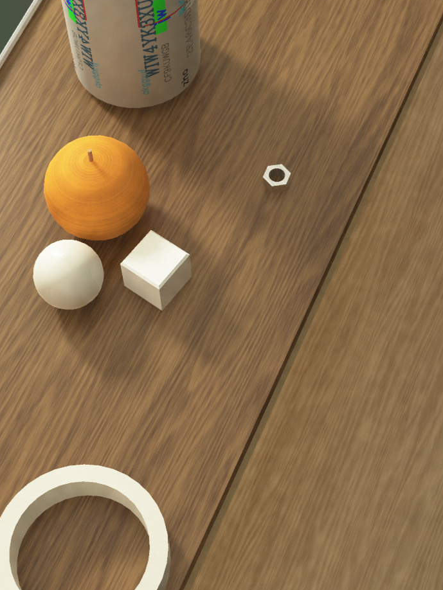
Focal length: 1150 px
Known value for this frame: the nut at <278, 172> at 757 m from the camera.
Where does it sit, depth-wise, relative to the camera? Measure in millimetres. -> I think there's been a mix-up: it looks like 757 mm, not 757 m.
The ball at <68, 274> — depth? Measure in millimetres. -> 681 mm
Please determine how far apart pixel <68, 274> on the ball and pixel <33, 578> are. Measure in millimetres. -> 176 mm
